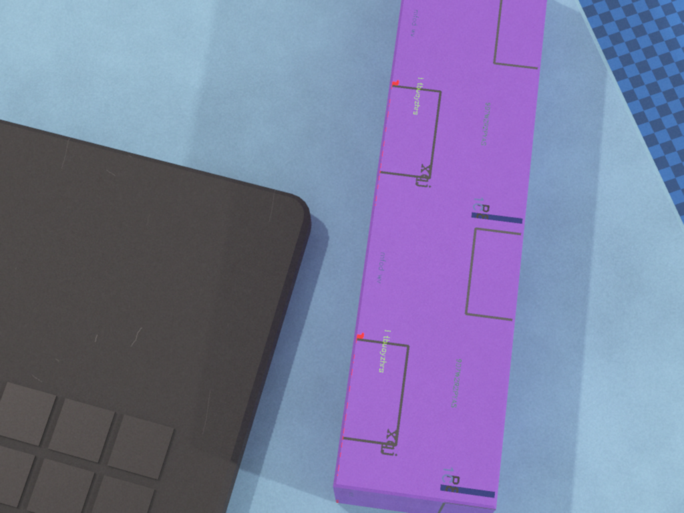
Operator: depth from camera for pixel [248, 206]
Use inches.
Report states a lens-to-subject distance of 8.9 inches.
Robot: 8.9 inches.
